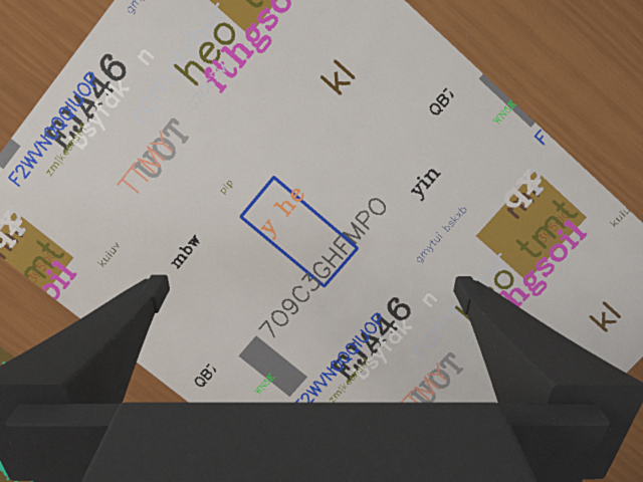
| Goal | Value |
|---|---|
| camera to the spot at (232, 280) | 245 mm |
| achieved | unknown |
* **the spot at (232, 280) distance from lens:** 211 mm.
